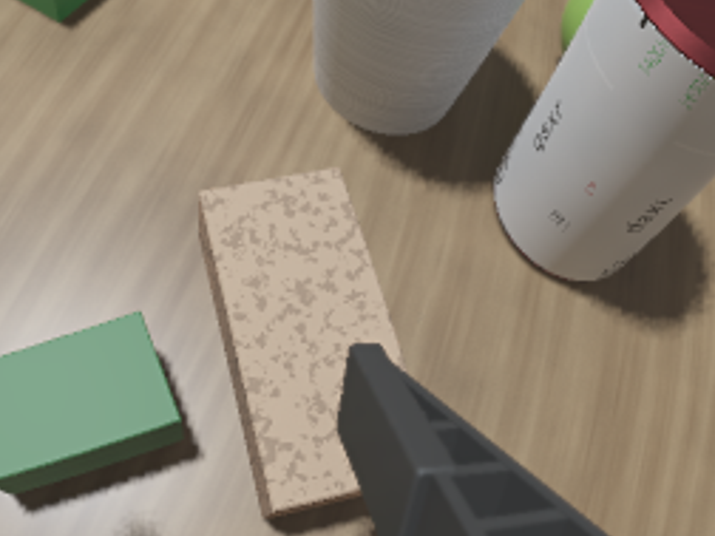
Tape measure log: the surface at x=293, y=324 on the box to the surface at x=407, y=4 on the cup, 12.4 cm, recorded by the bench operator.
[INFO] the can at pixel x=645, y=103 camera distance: 21.8 cm.
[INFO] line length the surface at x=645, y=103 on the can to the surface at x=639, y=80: 0.8 cm.
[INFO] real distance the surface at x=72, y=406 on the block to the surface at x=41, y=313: 6.5 cm.
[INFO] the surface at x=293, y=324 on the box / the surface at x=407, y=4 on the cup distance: 12.4 cm.
